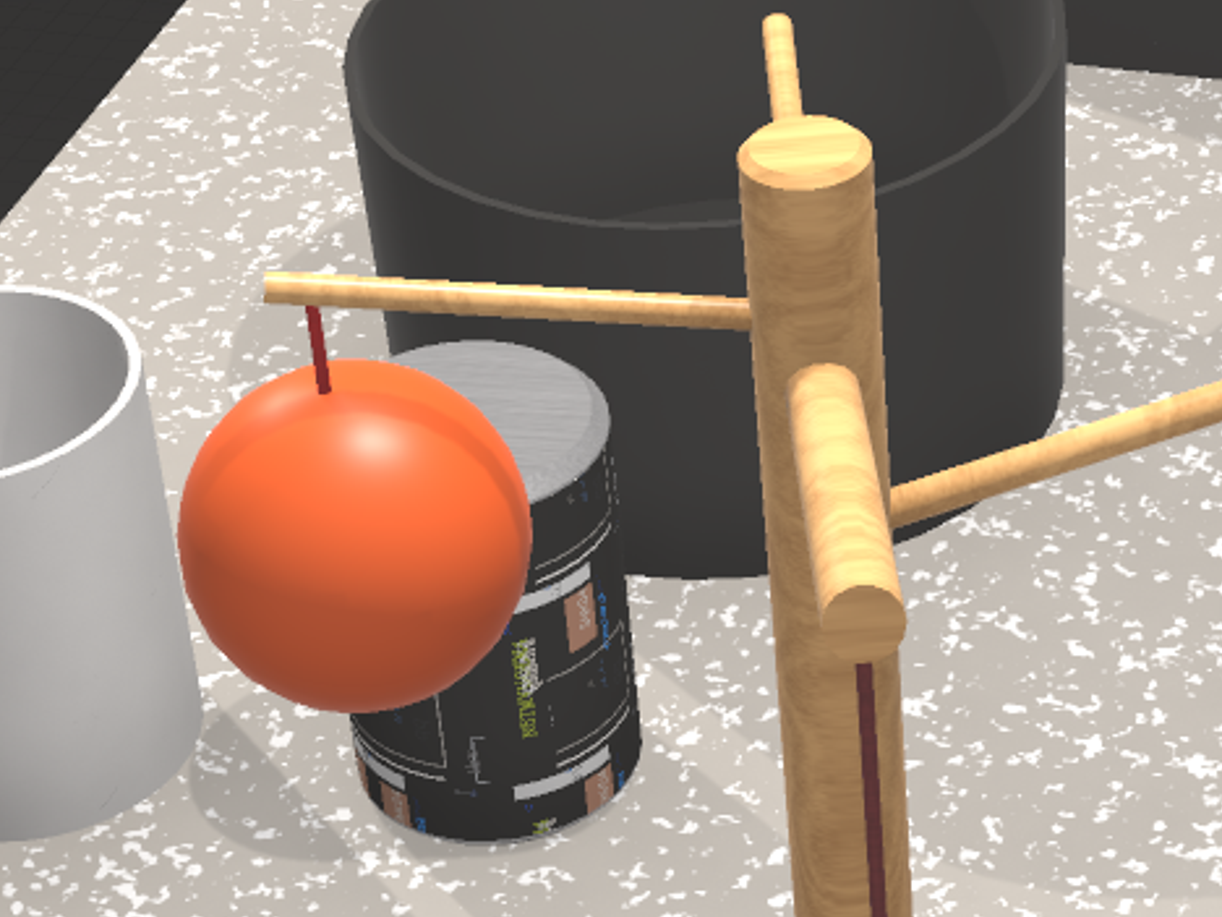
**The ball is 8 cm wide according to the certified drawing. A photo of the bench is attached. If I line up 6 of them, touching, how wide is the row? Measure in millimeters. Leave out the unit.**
480

